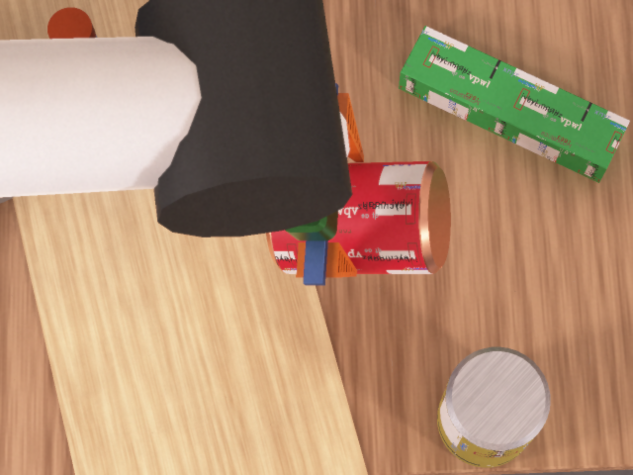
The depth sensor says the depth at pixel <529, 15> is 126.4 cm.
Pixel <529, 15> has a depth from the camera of 126.4 cm.
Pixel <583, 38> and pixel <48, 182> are 63.1 cm apart.
